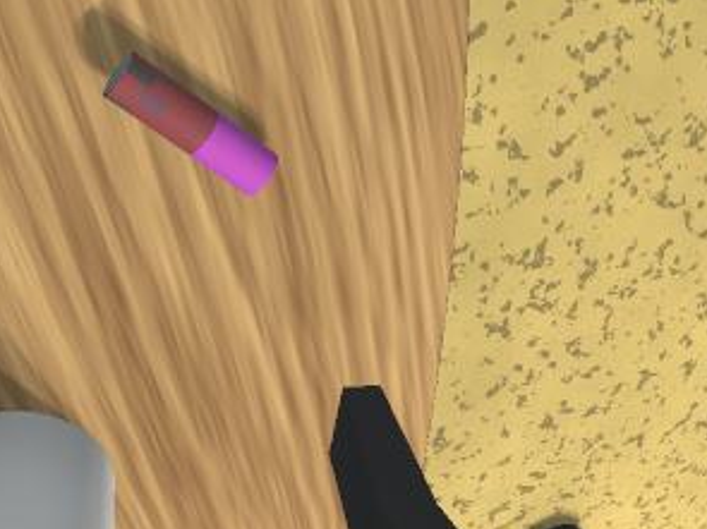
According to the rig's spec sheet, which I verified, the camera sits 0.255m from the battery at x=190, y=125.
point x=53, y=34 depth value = 0.244m.
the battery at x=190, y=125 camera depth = 0.255m.
